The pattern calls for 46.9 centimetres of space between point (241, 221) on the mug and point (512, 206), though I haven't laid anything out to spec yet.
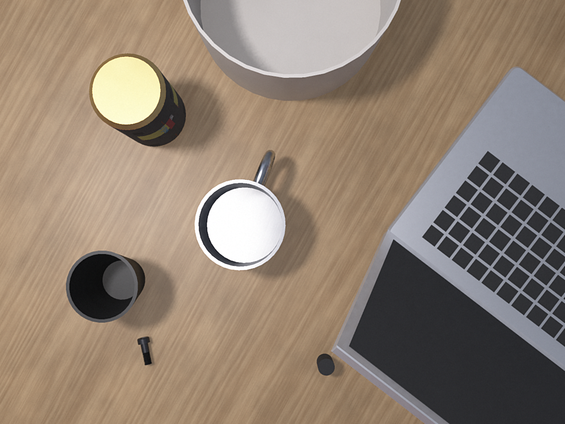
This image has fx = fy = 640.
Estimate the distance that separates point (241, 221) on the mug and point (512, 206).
~27.7 centimetres.
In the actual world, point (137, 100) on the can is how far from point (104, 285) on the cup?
~21.4 centimetres.
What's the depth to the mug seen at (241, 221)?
~65.8 centimetres.
